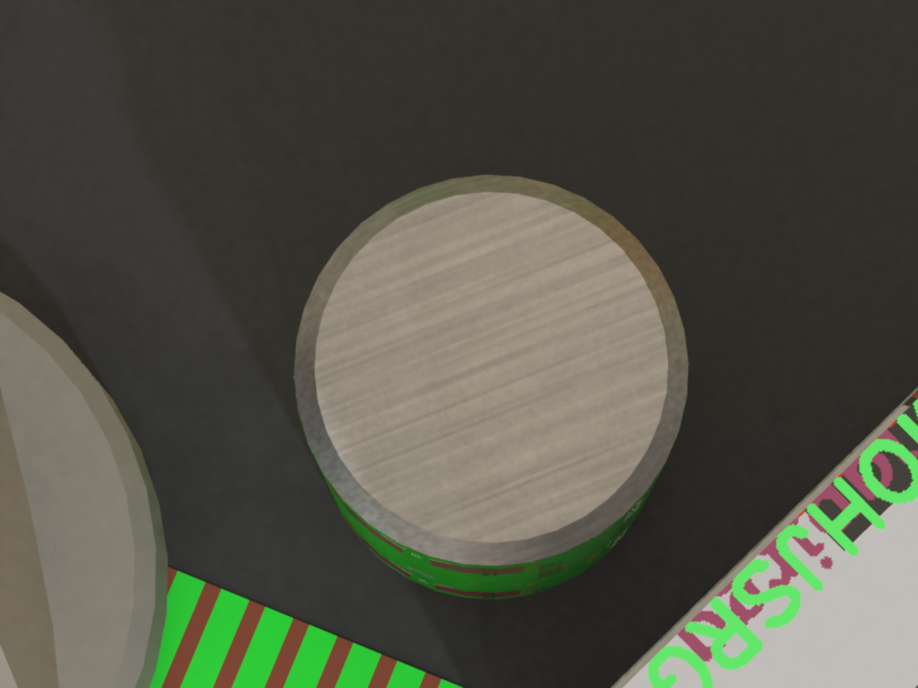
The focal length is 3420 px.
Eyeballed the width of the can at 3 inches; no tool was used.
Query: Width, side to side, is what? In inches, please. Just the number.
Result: 2.9
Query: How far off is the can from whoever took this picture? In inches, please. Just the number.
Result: 25.1
